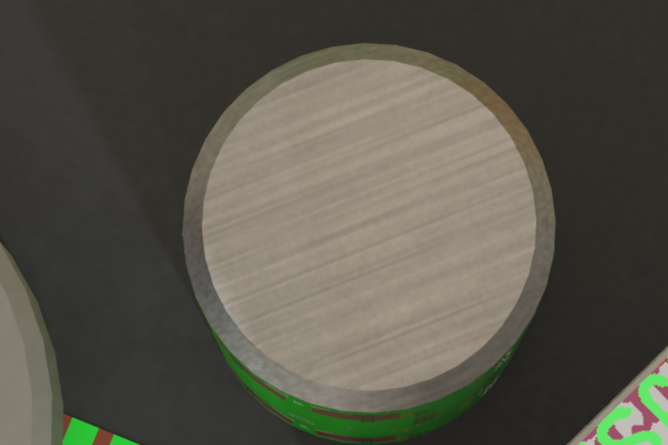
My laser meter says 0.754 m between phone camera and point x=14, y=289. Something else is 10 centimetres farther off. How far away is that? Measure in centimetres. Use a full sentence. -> That would be 85.4 centimetres.
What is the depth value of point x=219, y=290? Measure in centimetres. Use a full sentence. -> The z-distance from the camera to point x=219, y=290 is 67.3 centimetres.
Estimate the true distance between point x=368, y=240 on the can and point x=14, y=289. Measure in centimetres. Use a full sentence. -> The straight-line distance between point x=368, y=240 on the can and point x=14, y=289 is 11.5 centimetres.
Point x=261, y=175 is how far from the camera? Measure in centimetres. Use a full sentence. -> The depth of point x=261, y=175 is 67.6 centimetres.
